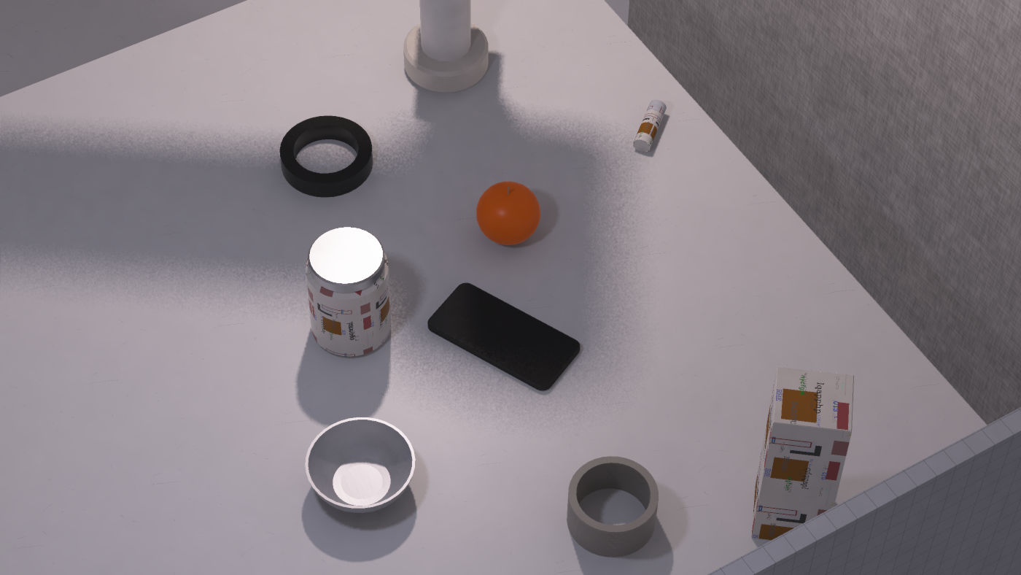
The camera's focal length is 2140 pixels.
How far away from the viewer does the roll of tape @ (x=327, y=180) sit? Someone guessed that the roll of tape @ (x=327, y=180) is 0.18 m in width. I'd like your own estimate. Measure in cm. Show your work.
Real size ≈ 10.6 cm
Endpoints: (281, 160), (372, 152)
Apparent size = sqrt((372 - 281)^2 + (160 - 152)^2) = 91 px
Distance = focal length * real size / apparent size = 2140 * 10.6 / 91 = 249.3 cm
